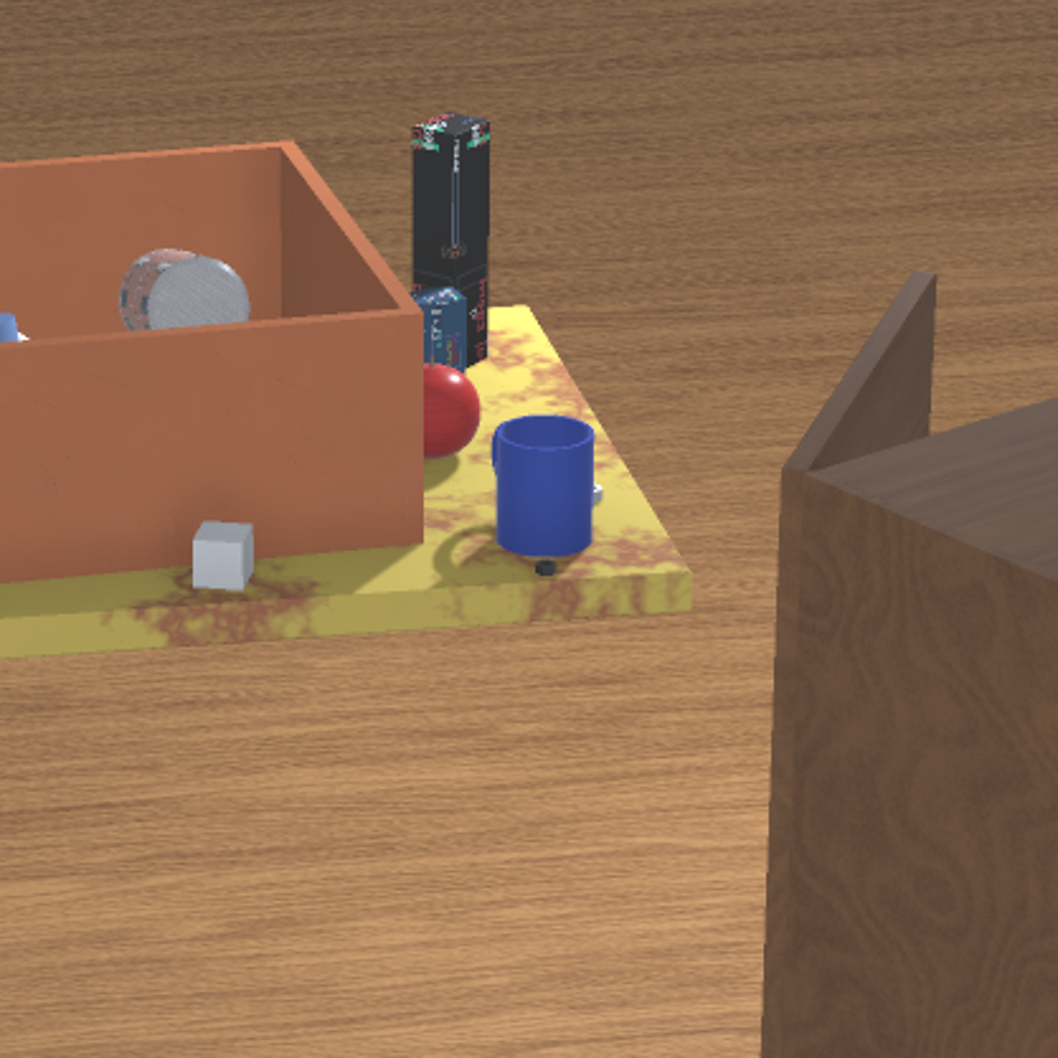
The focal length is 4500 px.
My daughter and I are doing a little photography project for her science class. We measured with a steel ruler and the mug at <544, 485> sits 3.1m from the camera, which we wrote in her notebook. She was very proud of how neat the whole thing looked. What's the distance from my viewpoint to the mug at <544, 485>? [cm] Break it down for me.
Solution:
Depth ≈ 310.0 cm (your figure)
There's nothing to calculate: the depth is 310.0 cm.
